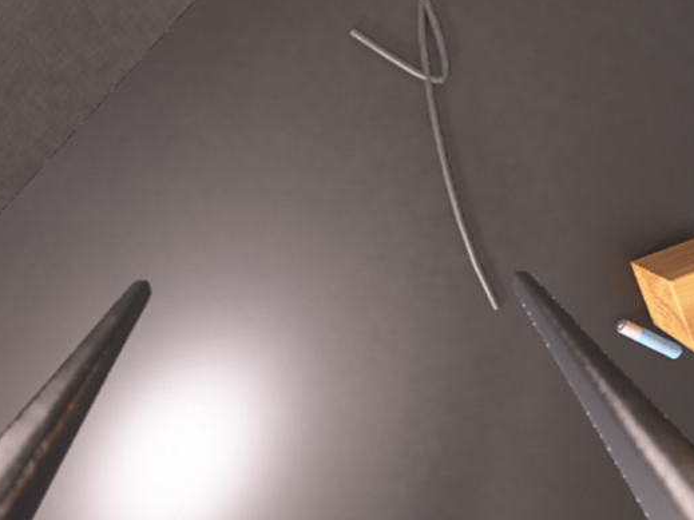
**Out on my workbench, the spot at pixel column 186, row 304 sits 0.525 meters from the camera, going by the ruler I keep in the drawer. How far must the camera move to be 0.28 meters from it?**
0.245 meters

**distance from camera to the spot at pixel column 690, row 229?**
~0.452 meters

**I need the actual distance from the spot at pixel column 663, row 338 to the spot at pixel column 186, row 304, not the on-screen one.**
~0.489 meters

